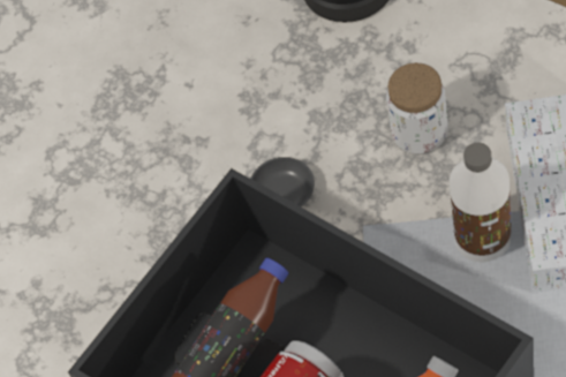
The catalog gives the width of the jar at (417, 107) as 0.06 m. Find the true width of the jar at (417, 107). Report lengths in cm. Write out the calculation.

True size ≈ 6.0 cm (your figure)
So the width is 6.0 cm.
